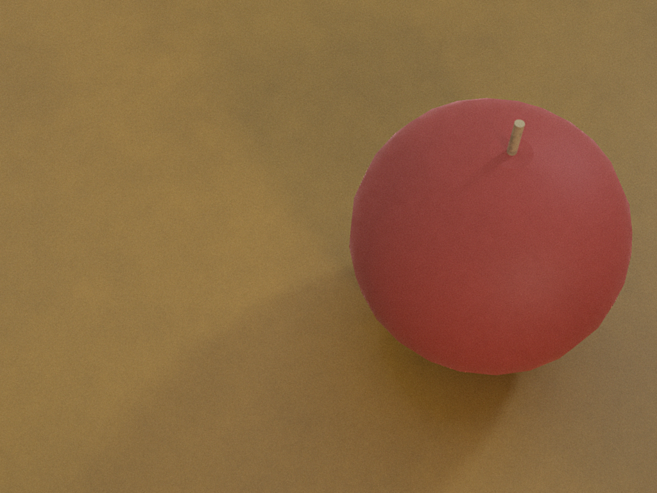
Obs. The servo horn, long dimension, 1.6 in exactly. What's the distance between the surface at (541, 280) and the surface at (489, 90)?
Around 5 in, point to point.
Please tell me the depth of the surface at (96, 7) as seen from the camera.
About 15 in from the camera.
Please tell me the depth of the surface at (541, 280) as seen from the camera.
9 in.
